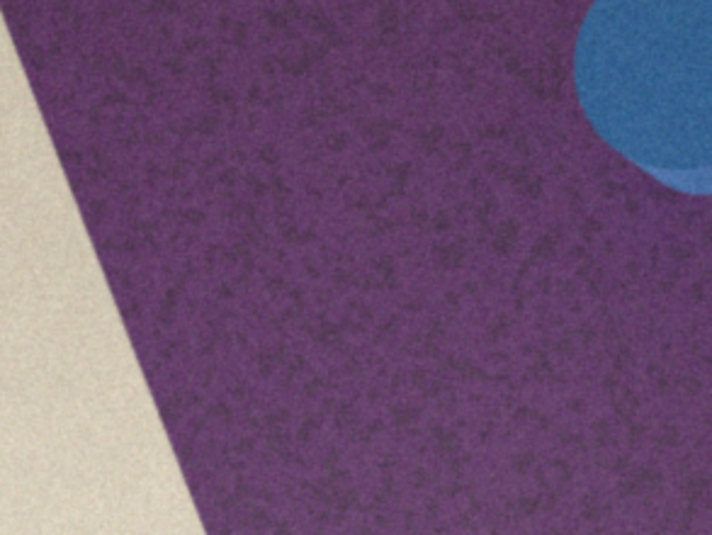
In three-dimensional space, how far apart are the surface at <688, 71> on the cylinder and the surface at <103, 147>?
roughly 6 inches
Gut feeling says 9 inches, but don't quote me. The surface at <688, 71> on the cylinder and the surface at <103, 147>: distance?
roughly 6 inches
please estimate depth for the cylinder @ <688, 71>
roughly 7 inches
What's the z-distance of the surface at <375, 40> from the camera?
roughly 10 inches
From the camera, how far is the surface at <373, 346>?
roughly 10 inches
